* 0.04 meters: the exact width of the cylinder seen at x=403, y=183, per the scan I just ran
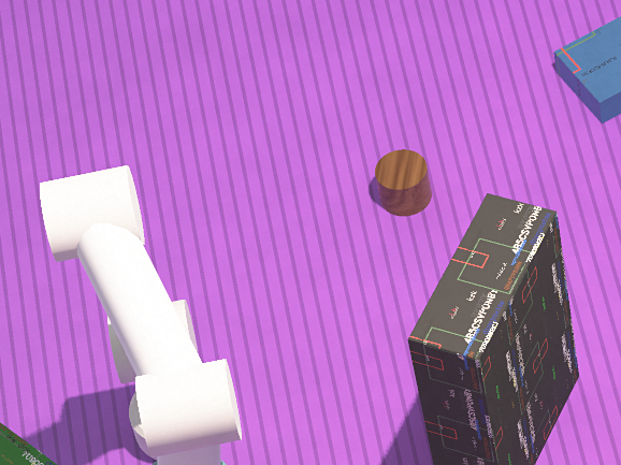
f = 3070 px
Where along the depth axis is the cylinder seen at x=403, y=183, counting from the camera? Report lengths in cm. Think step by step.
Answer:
True size = 4.0 cm (your figure)
Endpoints: (378, 187), (428, 177)
Size in the image = √((428 − 378)² + (187 − 177)²) = 51 px
Distance = focal length × true size / size in the image = 3070 × 4.0 / 51 = 240.8 cm
